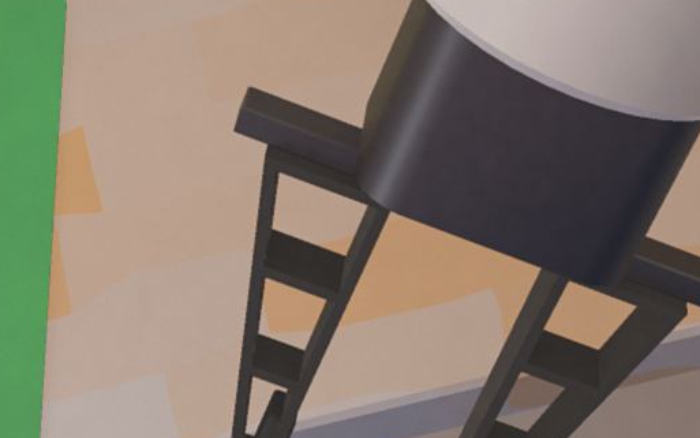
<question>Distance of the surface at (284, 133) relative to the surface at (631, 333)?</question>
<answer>Just about 82 millimeters.</answer>
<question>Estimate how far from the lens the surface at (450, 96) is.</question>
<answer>Its depth is about 422 millimeters.</answer>
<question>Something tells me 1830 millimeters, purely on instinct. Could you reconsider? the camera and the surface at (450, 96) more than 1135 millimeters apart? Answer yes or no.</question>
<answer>no</answer>
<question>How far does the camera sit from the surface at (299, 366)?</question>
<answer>481 millimeters from the camera.</answer>
